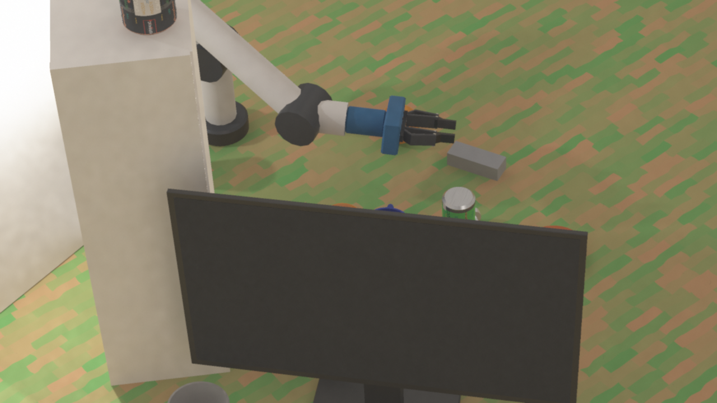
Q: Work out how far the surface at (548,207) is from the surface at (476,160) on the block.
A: Around 0.15 m
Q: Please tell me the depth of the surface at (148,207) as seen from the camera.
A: Around 2.66 m
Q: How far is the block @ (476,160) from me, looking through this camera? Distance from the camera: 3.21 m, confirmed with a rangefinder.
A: 3.21 m
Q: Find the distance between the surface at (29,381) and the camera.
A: Around 2.92 m
